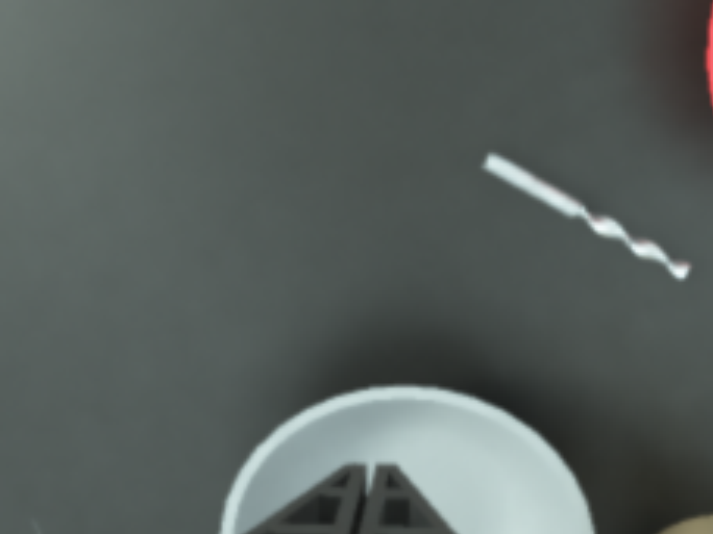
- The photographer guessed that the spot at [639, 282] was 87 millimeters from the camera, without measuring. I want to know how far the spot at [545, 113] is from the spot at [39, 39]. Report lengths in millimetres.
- about 125 millimeters
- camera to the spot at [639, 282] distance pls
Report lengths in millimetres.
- about 239 millimeters
